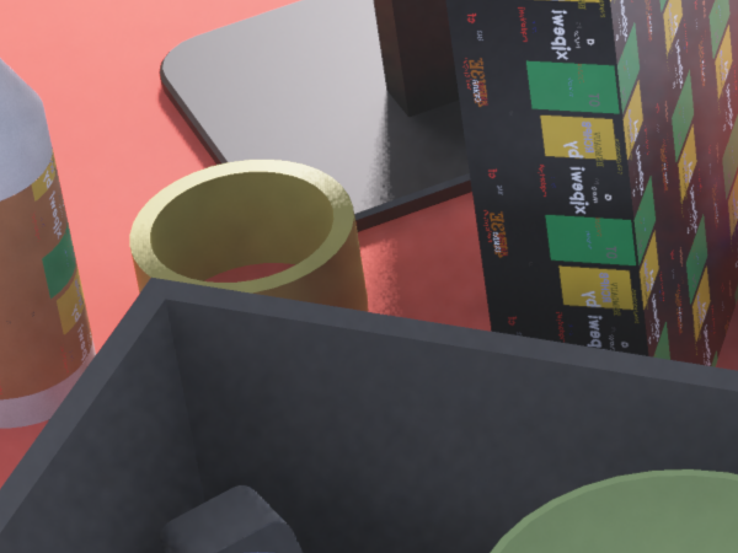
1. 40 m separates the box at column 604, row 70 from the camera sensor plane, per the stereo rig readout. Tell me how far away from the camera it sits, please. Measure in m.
About 1.48 m, going by the photo. Is 40 m a typo?
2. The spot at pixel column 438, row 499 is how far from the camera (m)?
1.56 m.
